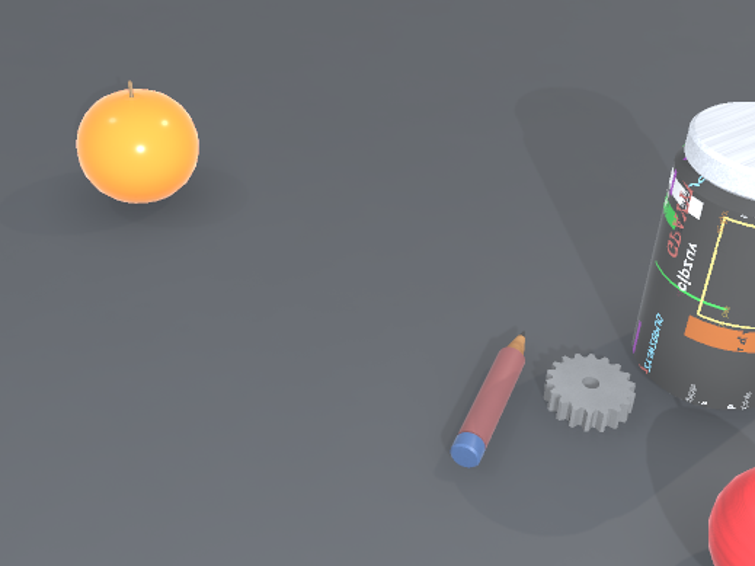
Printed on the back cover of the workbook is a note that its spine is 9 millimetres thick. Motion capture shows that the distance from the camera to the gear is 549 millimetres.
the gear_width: 50 millimetres
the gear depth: 549 millimetres
